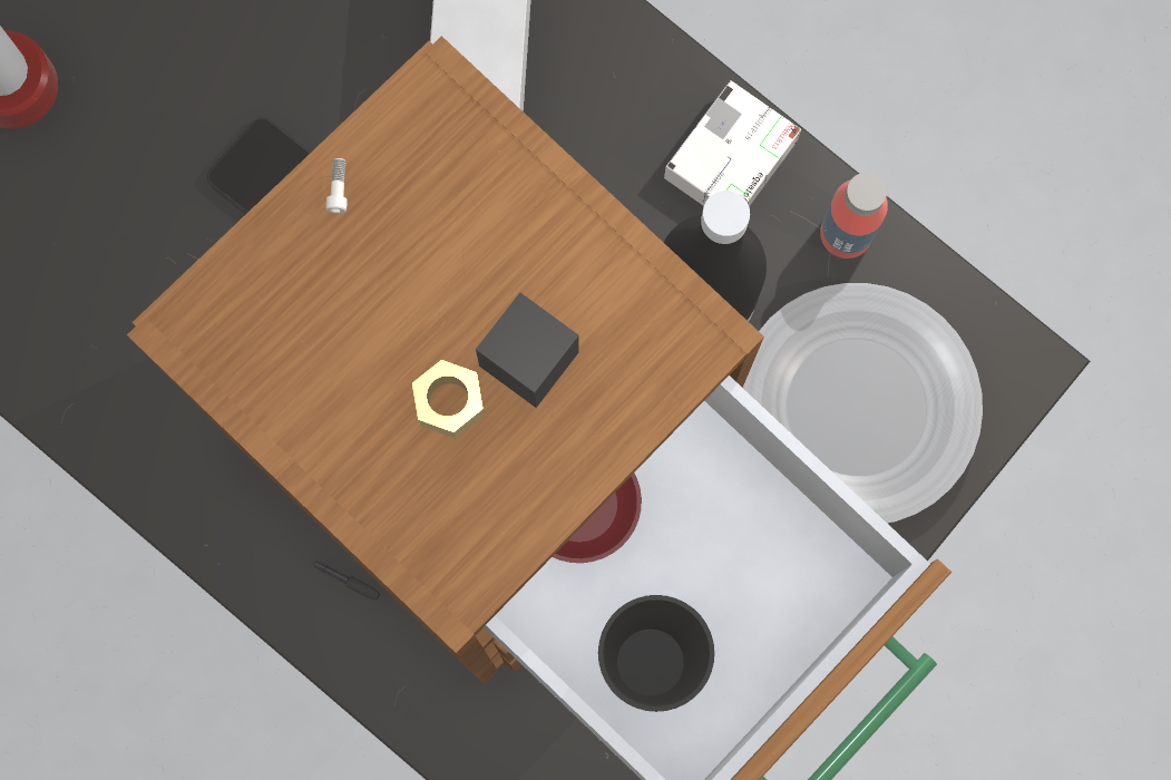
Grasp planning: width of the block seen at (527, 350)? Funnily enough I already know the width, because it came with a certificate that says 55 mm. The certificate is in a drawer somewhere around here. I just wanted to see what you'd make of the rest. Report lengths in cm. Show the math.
True size = 5.5 cm, as given
Answer: 5.5 cm
